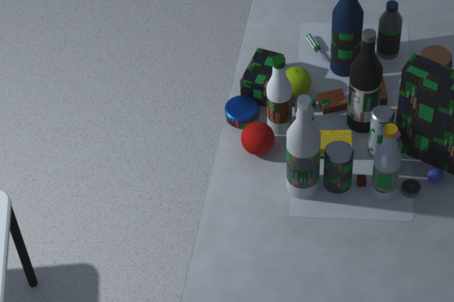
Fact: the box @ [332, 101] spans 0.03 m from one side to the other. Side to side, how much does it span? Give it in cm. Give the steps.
Real span = 3.0 cm (from the question)
Answer: 3.0 cm
